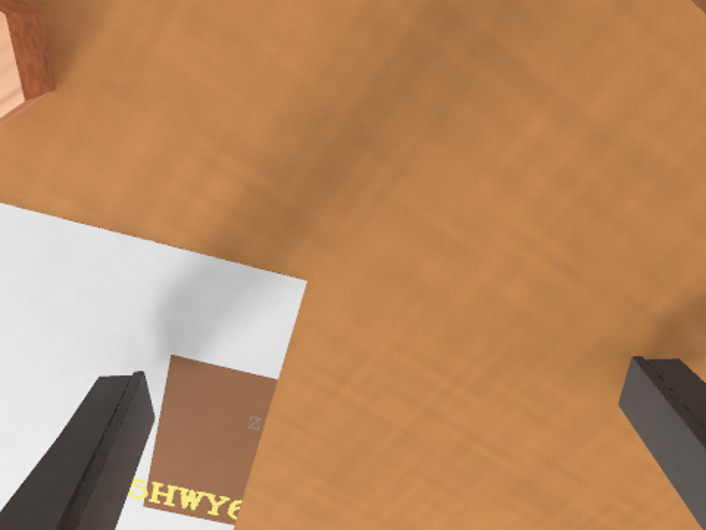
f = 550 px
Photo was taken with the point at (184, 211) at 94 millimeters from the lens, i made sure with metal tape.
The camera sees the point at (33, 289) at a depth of 100 millimeters.
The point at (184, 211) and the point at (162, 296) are 18 millimeters apart.
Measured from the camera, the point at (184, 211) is 94 millimeters away.
